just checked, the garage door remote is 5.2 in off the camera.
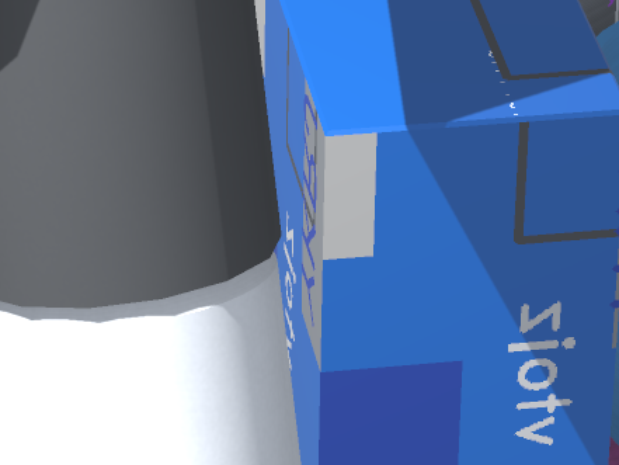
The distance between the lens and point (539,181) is 30.6 in.
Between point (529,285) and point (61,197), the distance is 11.8 in.
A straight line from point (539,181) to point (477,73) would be 1 in long.
